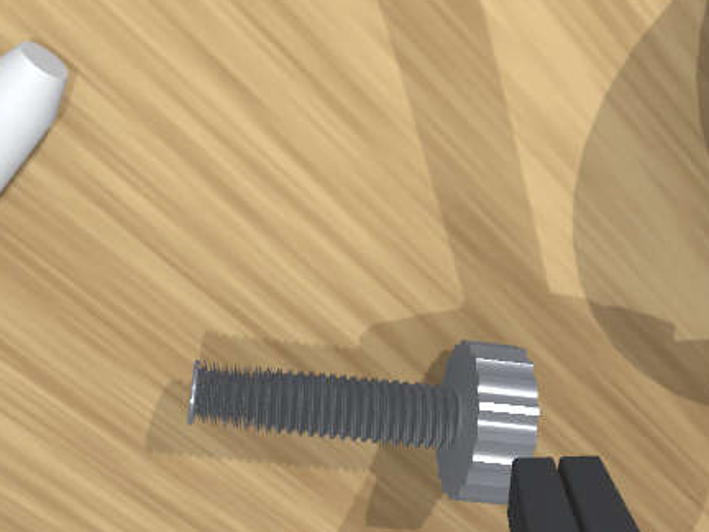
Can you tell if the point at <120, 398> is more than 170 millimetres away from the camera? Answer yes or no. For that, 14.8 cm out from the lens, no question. no
